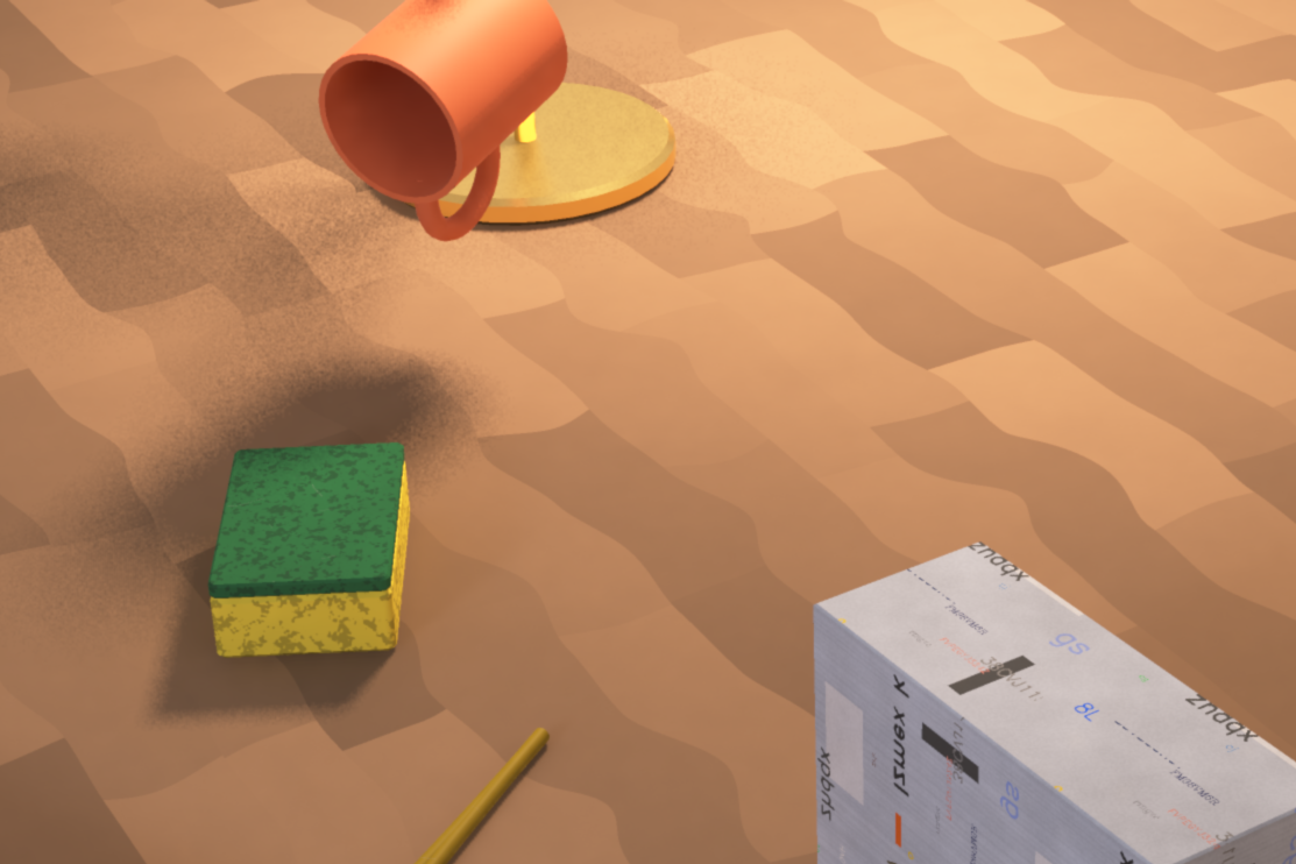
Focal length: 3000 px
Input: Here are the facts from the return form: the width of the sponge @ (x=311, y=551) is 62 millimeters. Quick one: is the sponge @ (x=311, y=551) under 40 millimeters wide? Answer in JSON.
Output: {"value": false}
